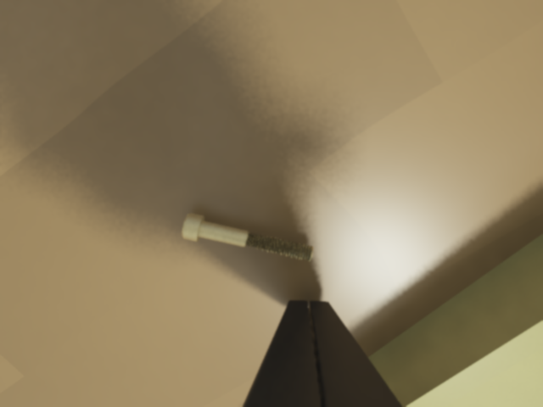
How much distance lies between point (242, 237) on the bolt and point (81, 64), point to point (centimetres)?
I'd say 6.3 cm.
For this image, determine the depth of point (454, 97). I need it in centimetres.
8.1 cm, roughly.
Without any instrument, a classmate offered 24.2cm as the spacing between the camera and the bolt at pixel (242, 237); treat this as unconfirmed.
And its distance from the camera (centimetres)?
Looks like 8.9 cm.
